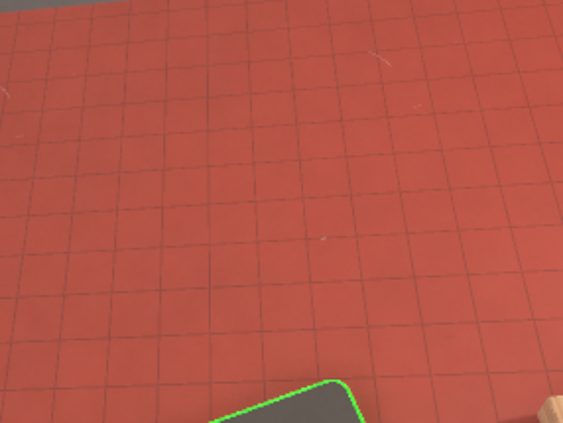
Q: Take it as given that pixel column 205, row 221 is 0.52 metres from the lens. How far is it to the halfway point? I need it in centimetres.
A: 26 cm.
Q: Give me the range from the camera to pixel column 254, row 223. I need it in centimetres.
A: 51.8 cm.
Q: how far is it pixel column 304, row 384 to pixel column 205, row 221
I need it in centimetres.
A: 12.1 cm.
